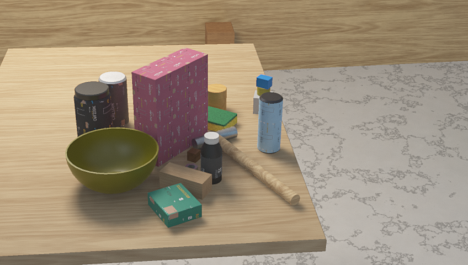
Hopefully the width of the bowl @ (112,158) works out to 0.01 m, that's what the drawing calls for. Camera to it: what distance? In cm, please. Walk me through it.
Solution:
True size ≈ 18.9 cm
Endpoints: (66, 160), (156, 160)
Size in the image = 156 - 66 = 90 px
Focal length ≈ 690 px
Depth = focal length × true size / size in the image = 690 × 18.9 / 90 = 144.9 cm
